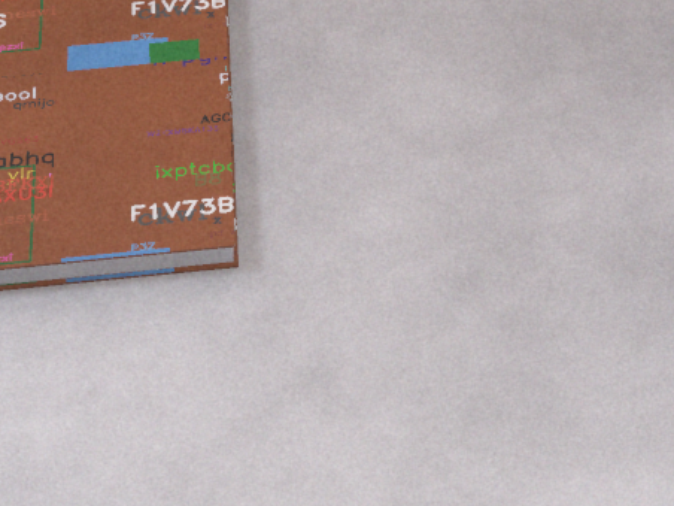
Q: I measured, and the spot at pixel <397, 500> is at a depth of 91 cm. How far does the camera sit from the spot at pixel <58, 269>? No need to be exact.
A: 100 cm
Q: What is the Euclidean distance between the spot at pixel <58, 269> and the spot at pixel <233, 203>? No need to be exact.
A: 8 cm
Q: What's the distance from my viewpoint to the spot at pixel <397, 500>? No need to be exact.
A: 91 cm
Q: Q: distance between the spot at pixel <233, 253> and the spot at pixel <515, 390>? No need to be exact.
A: 15 cm
